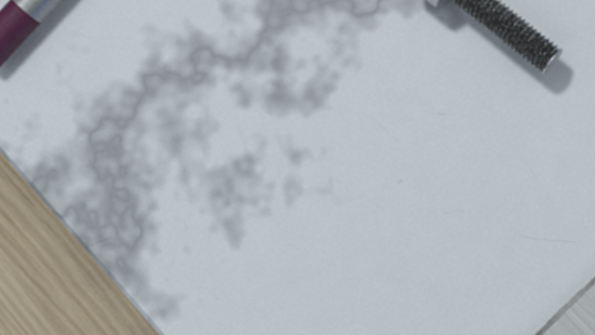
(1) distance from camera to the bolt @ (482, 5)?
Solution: 445 millimetres
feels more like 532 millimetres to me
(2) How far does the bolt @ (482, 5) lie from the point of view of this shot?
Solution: 445 millimetres
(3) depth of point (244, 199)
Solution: 470 millimetres
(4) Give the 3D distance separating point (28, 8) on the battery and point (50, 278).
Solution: 794 millimetres
